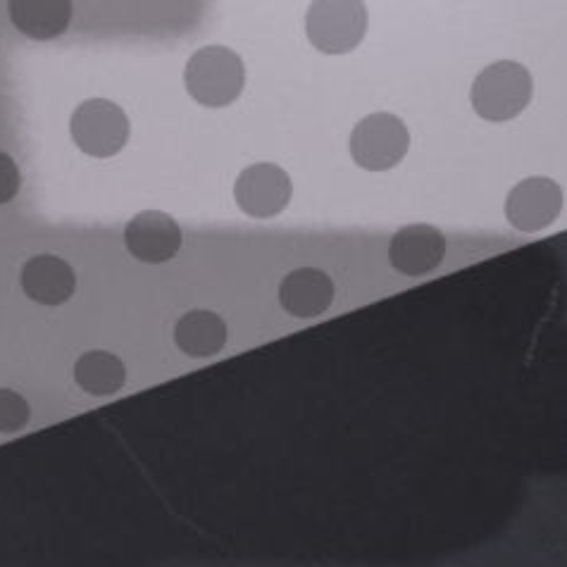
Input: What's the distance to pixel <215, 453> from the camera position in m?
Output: Maybe 0.141 m.
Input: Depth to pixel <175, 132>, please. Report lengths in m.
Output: Estimated at 0.12 m.
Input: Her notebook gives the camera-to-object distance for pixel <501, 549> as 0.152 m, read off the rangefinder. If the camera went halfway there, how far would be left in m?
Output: It works out to 0.076 m.
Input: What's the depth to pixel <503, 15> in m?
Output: That's 0.118 m.
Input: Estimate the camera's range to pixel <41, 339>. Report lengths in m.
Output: 0.13 m.
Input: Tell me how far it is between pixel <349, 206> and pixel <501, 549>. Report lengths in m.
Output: 0.066 m
